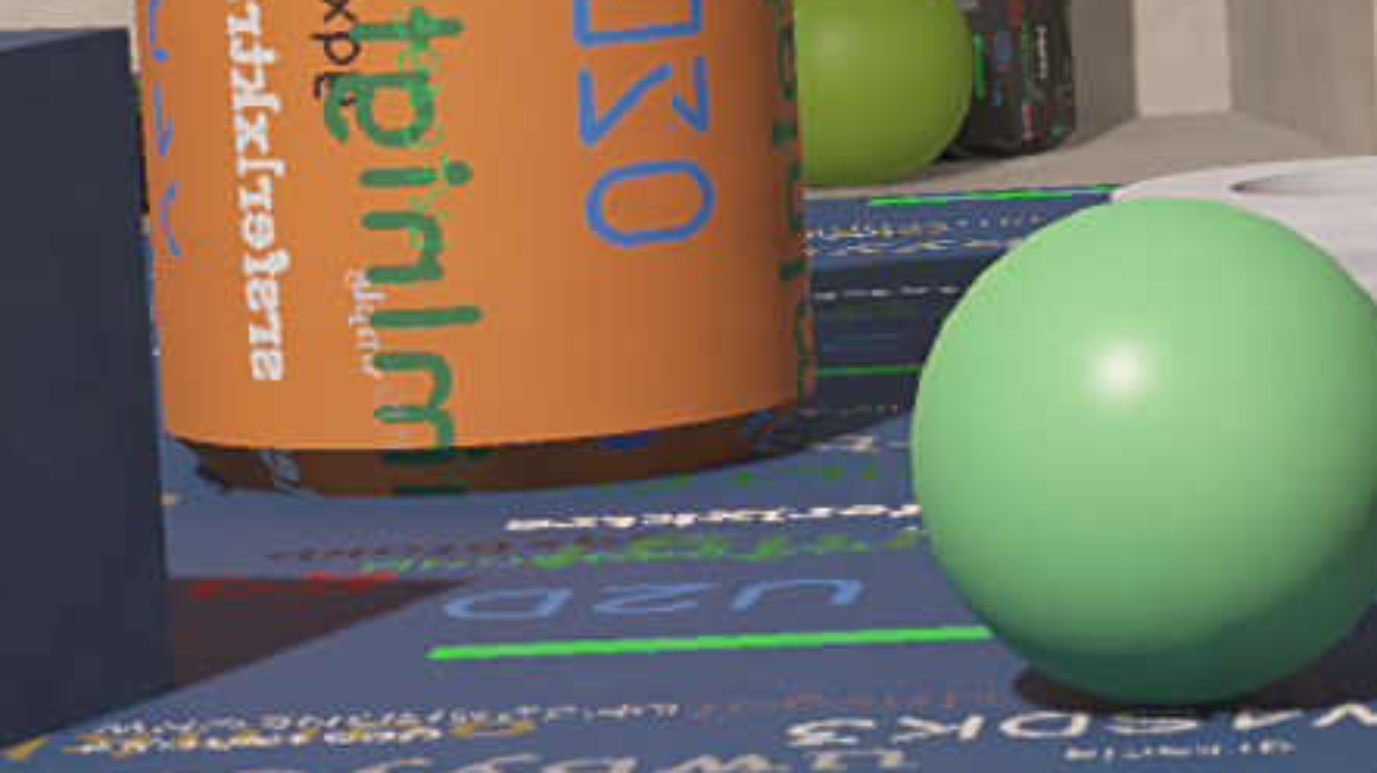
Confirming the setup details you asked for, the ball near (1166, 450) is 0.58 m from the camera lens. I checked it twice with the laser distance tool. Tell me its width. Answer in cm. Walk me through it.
Distance ≈ 58.0 cm (given)
Edge pixels: (987, 271), (1348, 632)
Apparent size = √((1348 − 987)² + (632 − 271)²) = 511 px
Focal length ≈ 7490 px
True size = distance × apparent size ÷ focal length = 58.0 × 511 ÷ 7490 = 4.0 cm
